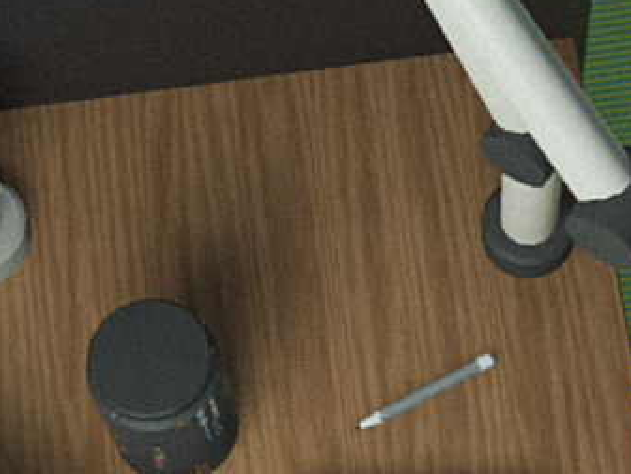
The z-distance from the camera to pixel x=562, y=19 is 5.4 feet.
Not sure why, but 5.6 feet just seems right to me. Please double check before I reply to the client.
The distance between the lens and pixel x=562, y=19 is 5.4 feet.
